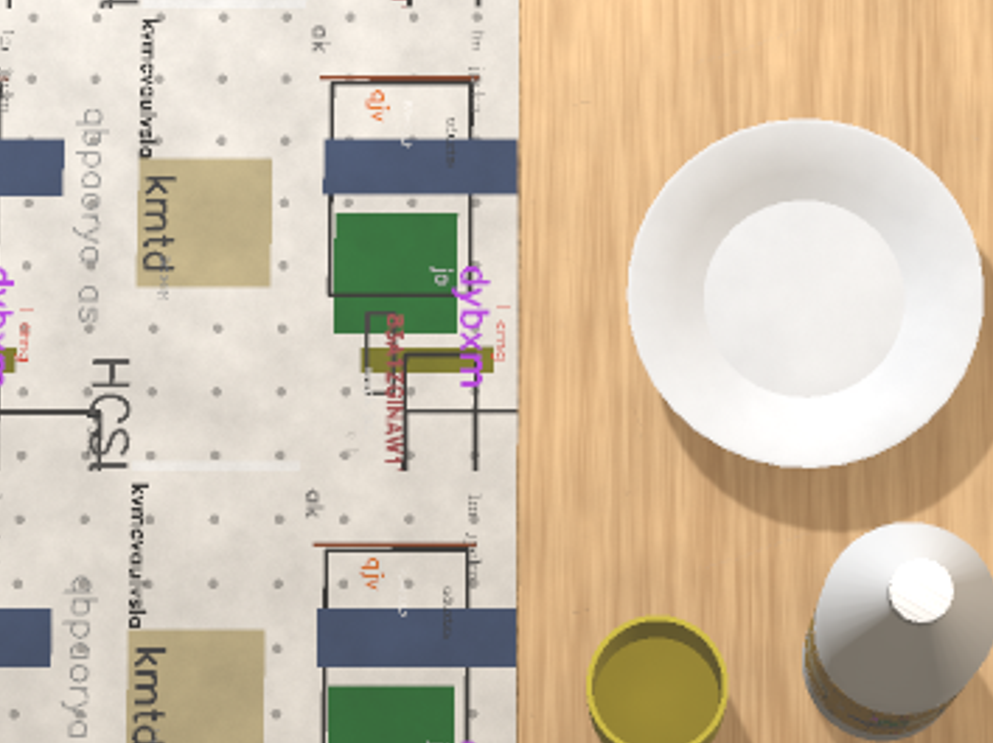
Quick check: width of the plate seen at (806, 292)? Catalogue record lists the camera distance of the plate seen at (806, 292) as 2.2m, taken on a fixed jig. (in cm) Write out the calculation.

Distance from the camera ≈ 220.0 cm, as given
Opposite edges: (629, 292), (983, 292)
Apparent size = 983 - 629 = 354 px
Focal length ≈ 3880 px
Actual size = distance from the camera · apparent size / focal length = 220.0 · 354 / 3880 = 20.1 cm
